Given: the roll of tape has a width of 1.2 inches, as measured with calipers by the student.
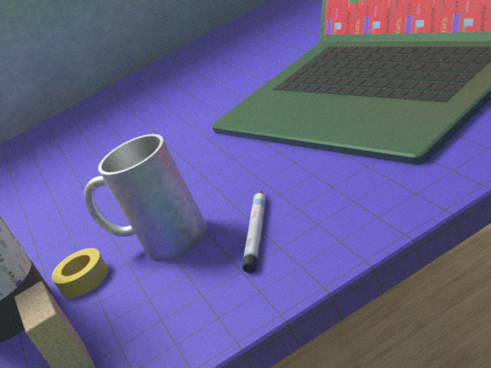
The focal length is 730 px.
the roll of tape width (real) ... 1.2 inches
